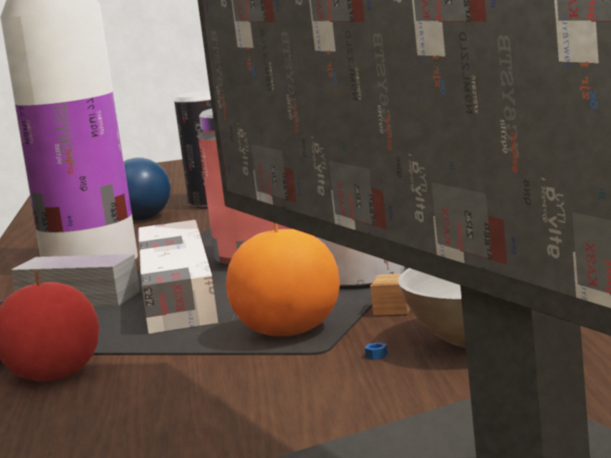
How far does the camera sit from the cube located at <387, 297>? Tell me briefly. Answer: That's 88.6 cm.
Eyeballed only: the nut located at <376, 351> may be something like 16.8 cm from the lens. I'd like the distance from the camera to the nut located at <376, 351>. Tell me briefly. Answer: 80.1 cm, roughly.
